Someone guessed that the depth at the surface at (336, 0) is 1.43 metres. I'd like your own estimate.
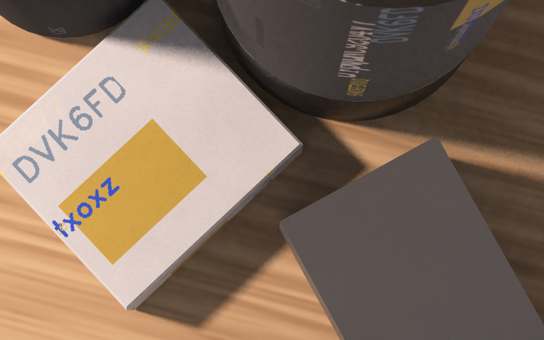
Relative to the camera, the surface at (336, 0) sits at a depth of 0.25 metres.
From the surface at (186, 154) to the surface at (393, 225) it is 0.07 metres.
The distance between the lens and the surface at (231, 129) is 0.38 metres.
